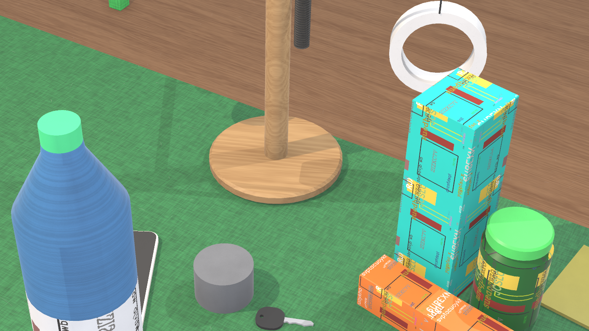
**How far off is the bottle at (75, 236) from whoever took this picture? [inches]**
29.4 in

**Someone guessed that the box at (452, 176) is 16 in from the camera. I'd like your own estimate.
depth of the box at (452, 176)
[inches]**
36.7 in

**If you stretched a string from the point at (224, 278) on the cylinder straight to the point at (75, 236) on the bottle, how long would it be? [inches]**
10.7 in

